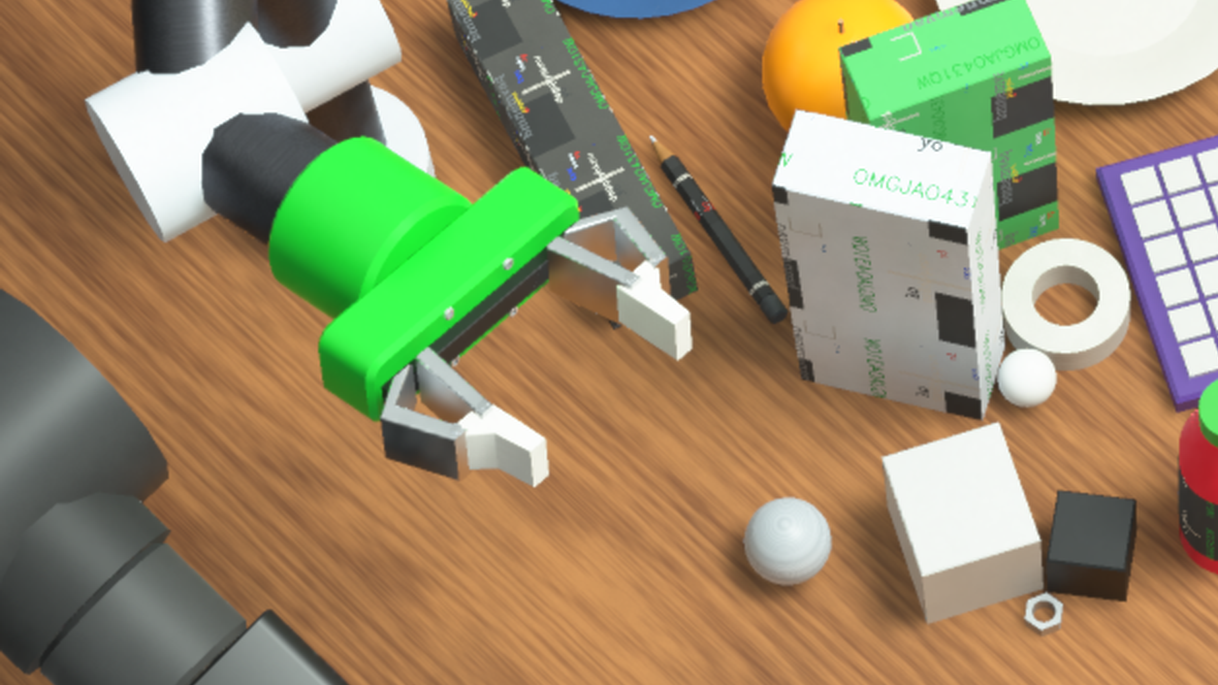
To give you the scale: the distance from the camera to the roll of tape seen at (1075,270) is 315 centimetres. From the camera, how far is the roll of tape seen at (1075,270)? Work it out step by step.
Depth ≈ 315.0 cm, as given
No estimate is needed, so the answer is 315.0 cm.
